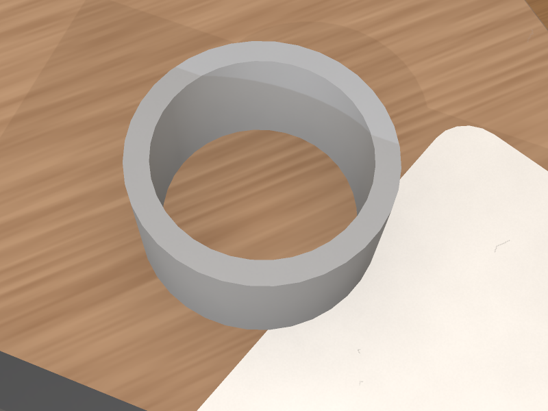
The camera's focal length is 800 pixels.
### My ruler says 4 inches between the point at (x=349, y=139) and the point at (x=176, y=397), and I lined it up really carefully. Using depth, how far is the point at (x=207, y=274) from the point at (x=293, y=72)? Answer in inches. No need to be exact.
3 inches.

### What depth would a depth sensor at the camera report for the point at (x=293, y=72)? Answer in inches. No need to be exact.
10 inches.

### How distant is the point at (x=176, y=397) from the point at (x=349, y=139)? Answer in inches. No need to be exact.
4 inches.

